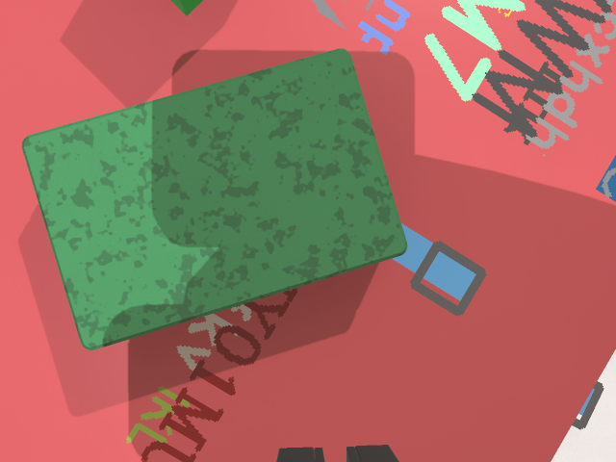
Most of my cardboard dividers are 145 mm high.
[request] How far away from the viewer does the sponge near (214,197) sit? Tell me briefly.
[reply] 139 mm, roughly.
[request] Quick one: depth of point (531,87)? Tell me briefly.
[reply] 173 mm or so.
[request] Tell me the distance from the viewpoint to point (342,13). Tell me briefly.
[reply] About 170 mm from the camera.
